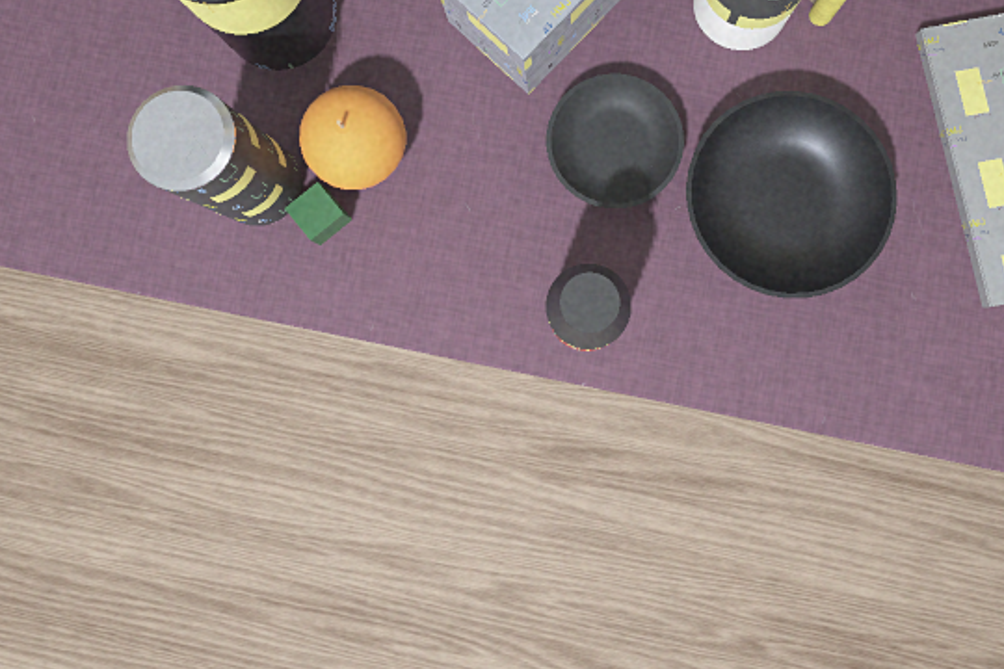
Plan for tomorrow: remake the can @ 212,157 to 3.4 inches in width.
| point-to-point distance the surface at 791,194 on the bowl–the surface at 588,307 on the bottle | 7.1 inches |
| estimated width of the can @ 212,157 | 2 inches |
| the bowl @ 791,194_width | 4.8 inches |
